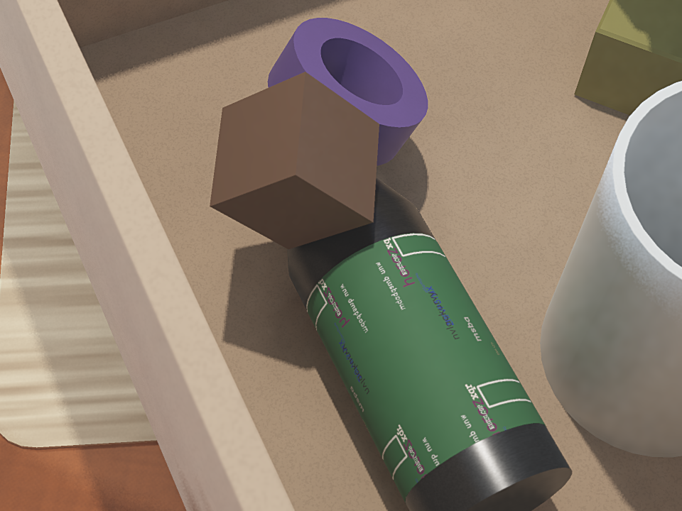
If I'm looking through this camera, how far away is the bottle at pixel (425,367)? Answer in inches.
13.6 inches from the camera.

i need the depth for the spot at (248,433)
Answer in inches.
About 8.1 inches from the camera.

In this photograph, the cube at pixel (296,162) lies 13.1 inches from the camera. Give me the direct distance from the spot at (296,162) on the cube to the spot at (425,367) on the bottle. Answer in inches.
Straight line: 2.8 inches.

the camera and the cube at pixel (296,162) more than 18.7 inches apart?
No

